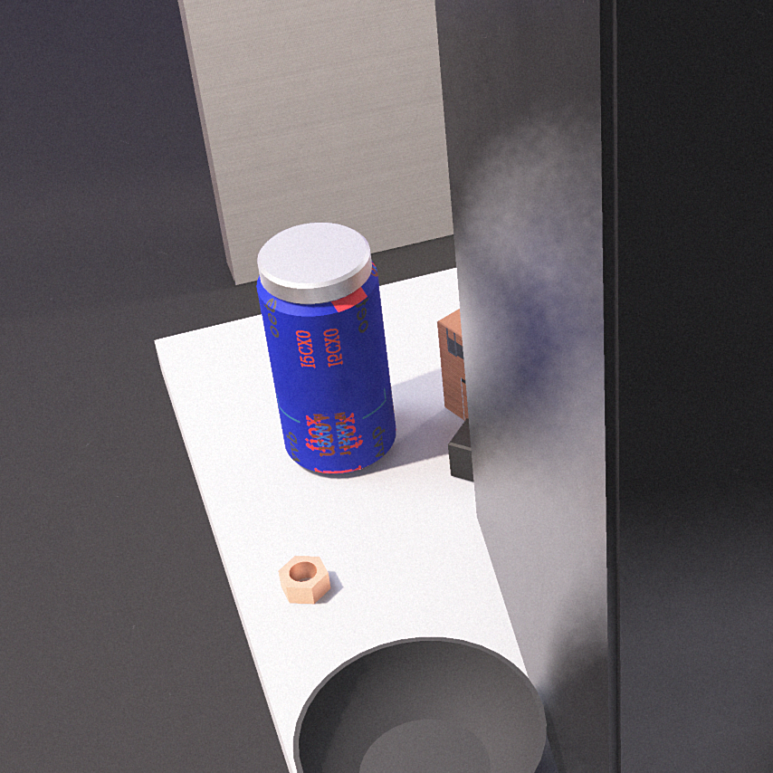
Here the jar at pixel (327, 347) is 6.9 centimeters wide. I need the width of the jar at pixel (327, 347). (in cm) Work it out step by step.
Real span = 6.9 cm (from the question)
Answer: 6.9 cm
